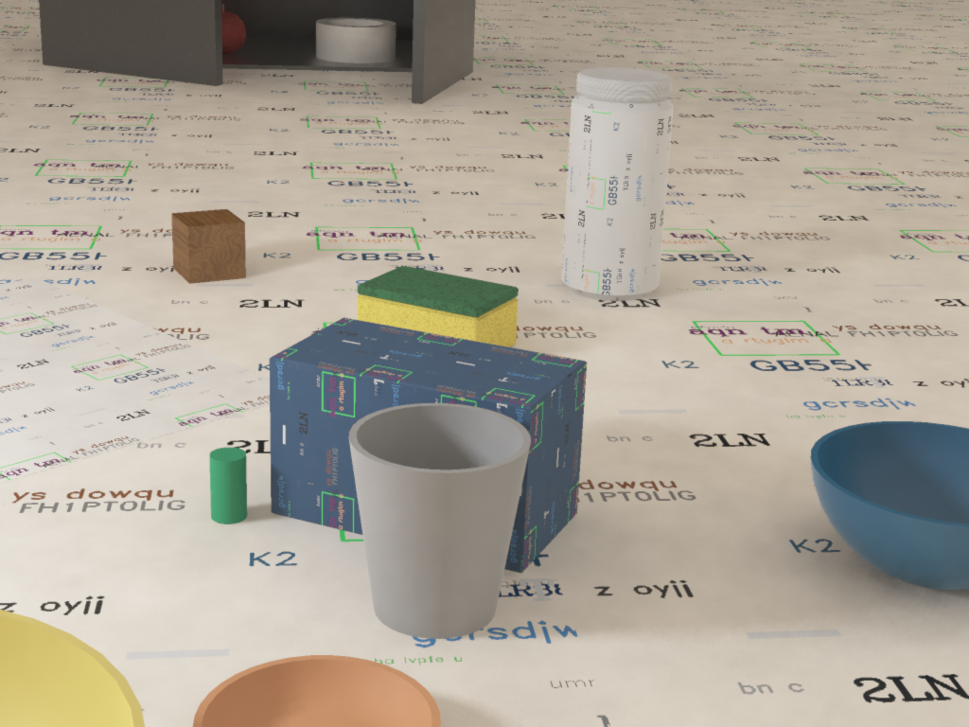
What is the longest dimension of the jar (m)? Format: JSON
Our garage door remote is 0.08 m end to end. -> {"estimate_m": 0.159}
